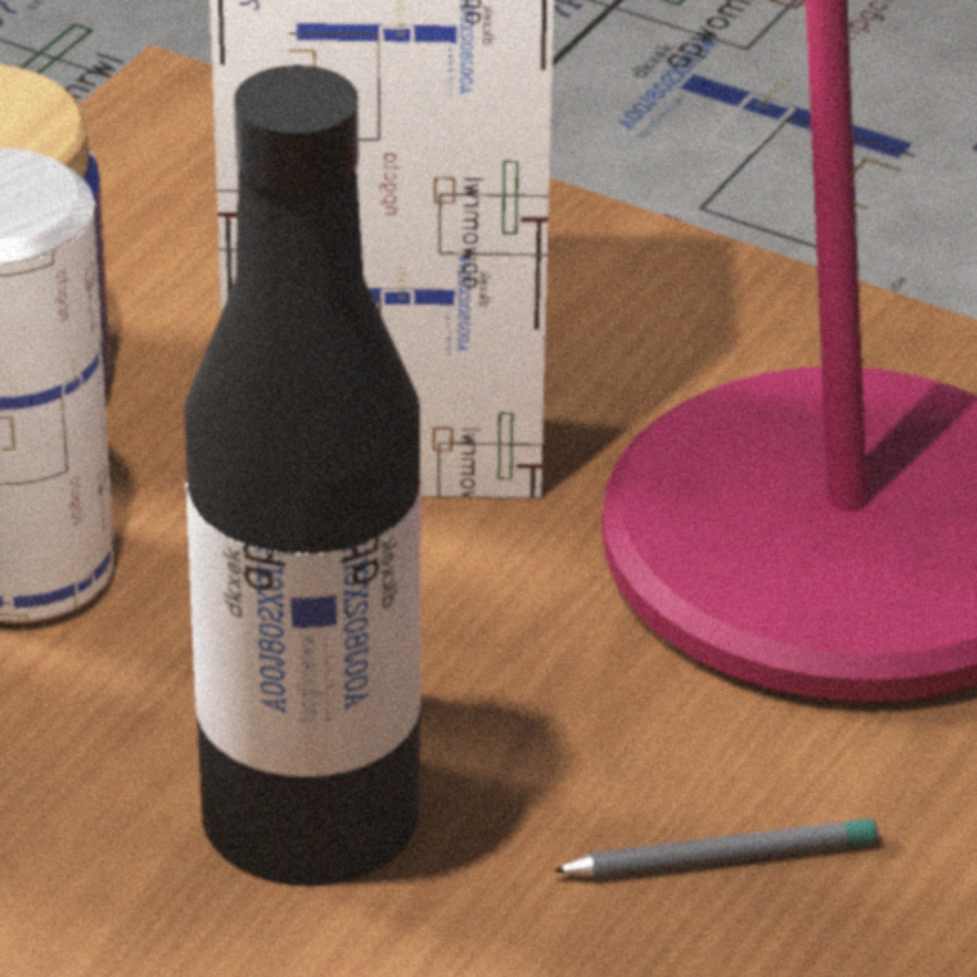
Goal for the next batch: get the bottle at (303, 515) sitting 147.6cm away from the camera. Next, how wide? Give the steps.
Distance ≈ 105.6 cm
Opposite edges: (188, 475), (419, 475)
Span in the image = 419 − 188 = 231 px
Focal length ≈ 4180 px
True span = distance × span in the image / focal length = 105.6 × 231 / 4180 = 5.8 cm
